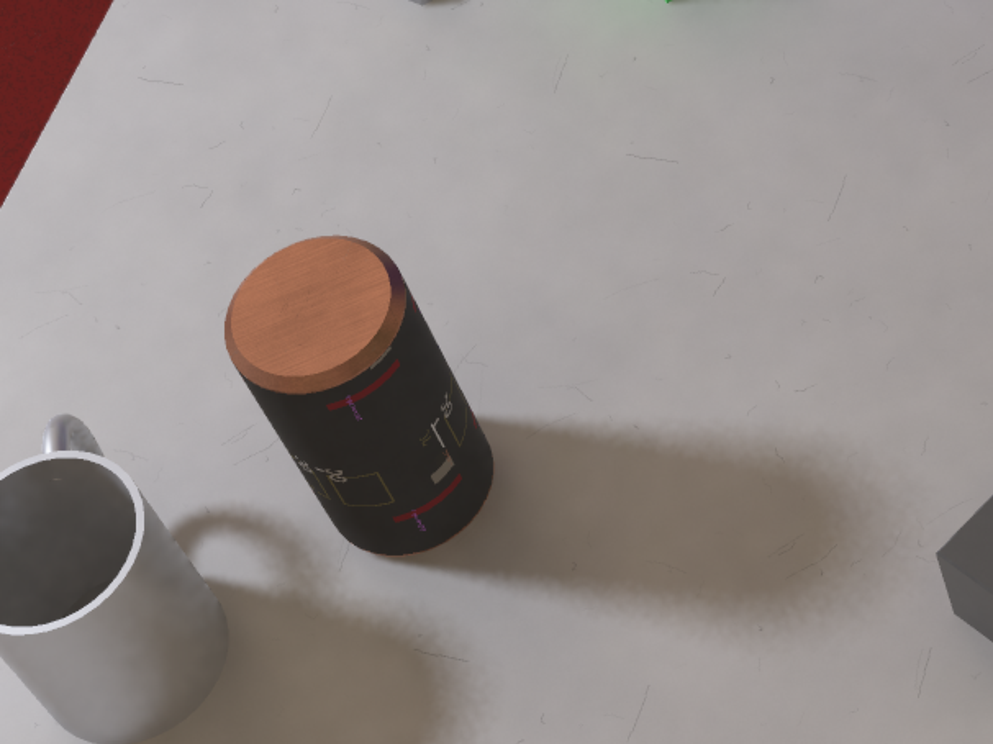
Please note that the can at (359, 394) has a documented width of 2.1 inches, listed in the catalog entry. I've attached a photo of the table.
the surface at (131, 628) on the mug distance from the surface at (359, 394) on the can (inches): 3.9
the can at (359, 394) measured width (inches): 2.1
